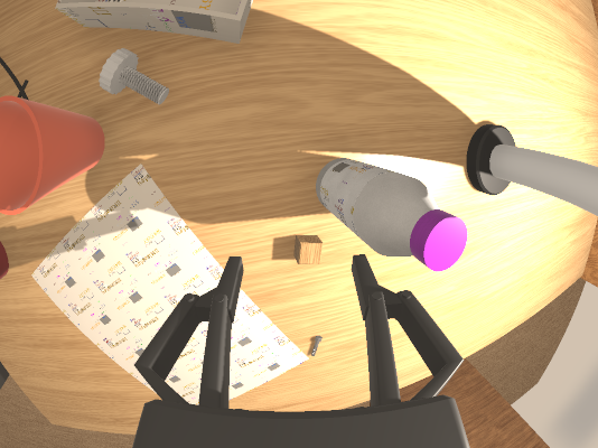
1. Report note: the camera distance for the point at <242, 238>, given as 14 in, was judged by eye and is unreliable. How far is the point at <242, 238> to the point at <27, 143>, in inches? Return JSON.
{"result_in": 9}
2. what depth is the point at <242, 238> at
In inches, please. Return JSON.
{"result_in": 10}
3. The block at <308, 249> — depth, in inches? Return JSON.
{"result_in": 10}
